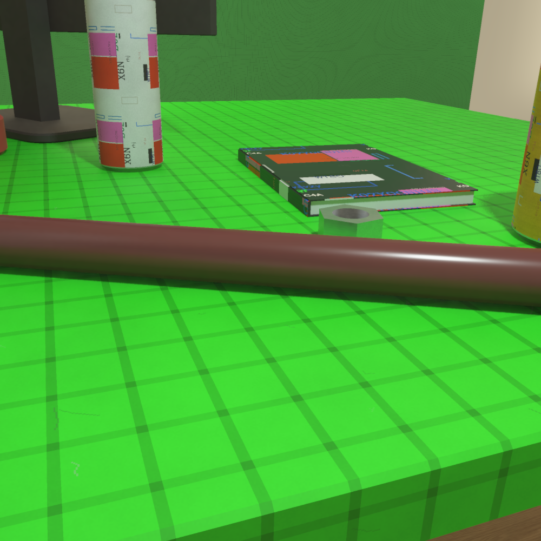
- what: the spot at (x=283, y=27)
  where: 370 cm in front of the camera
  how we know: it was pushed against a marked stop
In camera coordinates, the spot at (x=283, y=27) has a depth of 370 cm.
